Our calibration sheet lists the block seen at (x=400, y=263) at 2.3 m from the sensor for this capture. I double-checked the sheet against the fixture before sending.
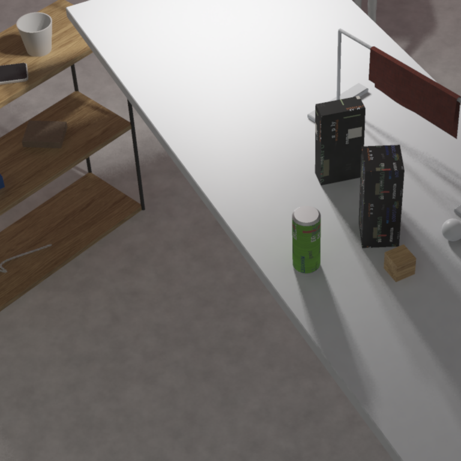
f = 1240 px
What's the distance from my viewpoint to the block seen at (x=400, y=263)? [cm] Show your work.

Distance = 230.0 cm, as given
Answer: 230.0 cm
